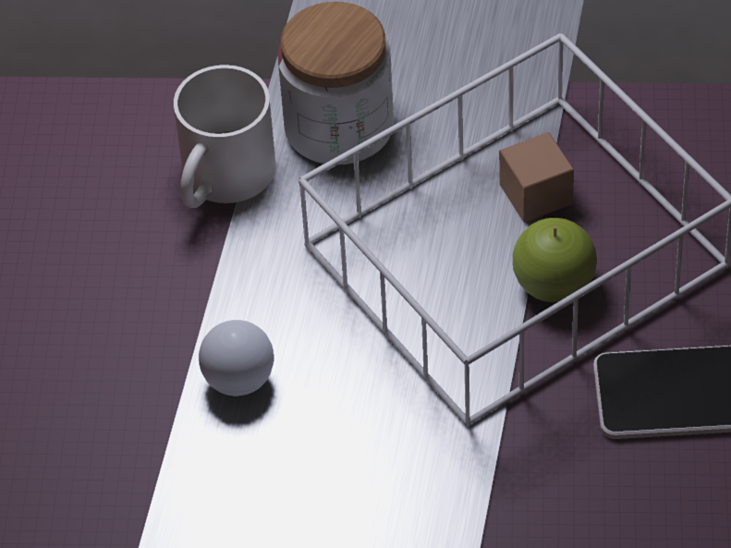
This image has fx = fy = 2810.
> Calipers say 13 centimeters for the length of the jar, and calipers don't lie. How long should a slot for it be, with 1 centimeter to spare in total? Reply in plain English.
It works out to 14 centimeters.
